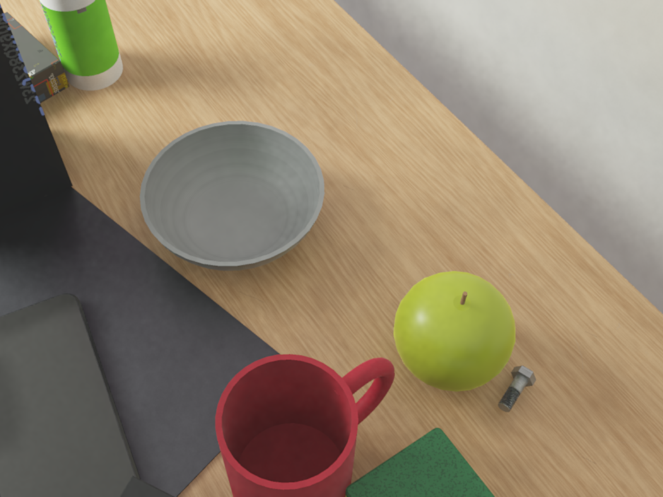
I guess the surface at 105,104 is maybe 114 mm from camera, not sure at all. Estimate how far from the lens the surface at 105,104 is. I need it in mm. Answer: about 604 mm
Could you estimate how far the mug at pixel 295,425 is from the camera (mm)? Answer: about 459 mm
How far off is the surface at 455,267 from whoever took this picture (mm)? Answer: about 527 mm
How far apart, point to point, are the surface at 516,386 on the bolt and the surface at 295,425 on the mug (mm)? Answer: about 130 mm
